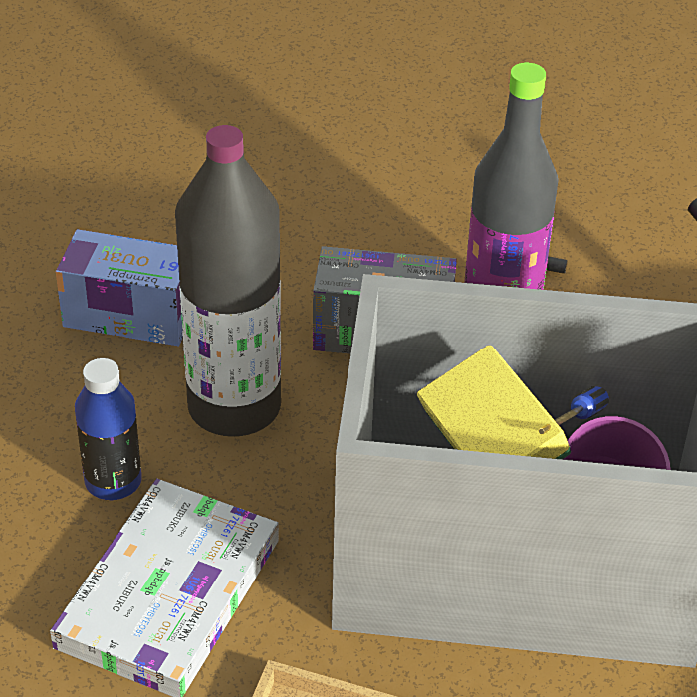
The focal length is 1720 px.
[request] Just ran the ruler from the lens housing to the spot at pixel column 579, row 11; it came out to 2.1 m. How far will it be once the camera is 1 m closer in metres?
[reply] 1.1 m
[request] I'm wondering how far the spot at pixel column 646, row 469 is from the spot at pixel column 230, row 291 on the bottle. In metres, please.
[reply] 0.4 m
